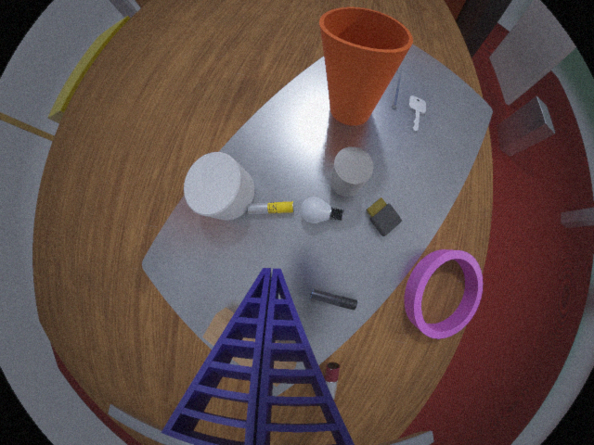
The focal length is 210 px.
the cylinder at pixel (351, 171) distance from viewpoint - 149 mm
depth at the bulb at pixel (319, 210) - 173 mm
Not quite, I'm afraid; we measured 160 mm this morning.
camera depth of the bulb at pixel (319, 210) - 160 mm
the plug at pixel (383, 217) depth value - 166 mm
